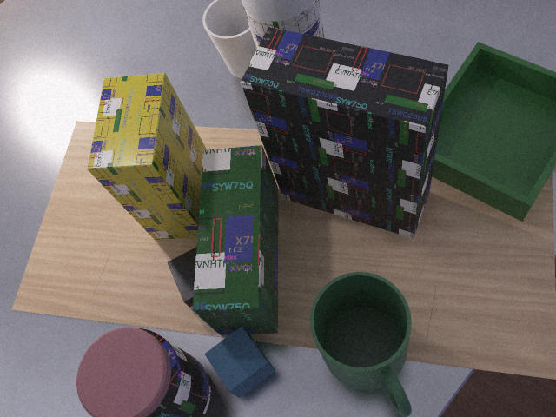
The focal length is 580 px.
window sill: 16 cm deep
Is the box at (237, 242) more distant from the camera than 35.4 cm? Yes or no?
yes
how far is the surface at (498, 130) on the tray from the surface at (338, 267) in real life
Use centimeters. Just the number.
23.1
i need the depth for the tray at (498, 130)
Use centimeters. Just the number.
63.4
